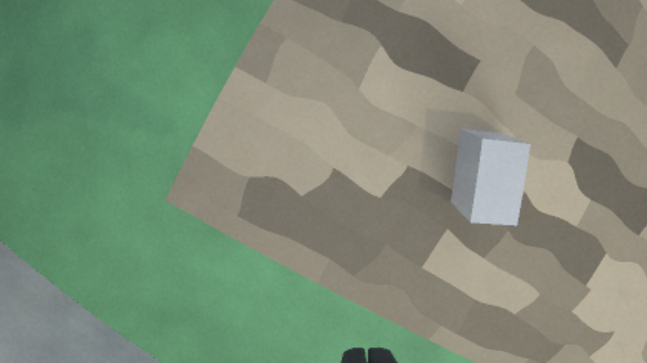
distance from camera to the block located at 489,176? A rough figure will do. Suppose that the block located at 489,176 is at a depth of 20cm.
20cm
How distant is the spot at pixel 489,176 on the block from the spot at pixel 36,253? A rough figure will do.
23cm
